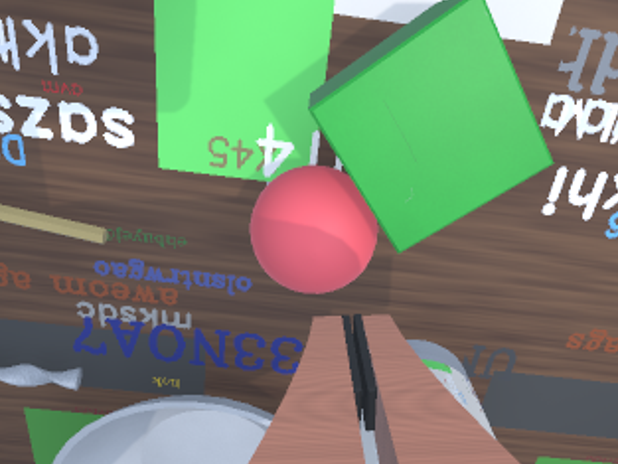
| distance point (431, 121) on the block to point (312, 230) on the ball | 4.4 centimeters |
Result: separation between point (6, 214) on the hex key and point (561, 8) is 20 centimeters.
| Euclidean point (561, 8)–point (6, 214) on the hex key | 20 centimeters |
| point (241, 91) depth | 17.1 centimeters |
